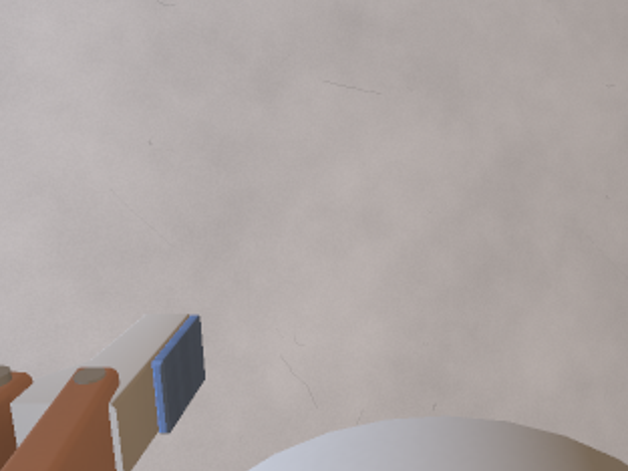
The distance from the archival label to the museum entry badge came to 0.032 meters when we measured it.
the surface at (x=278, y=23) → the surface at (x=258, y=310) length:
0.107 meters
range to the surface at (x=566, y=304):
0.287 meters
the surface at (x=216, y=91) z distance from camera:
0.266 meters
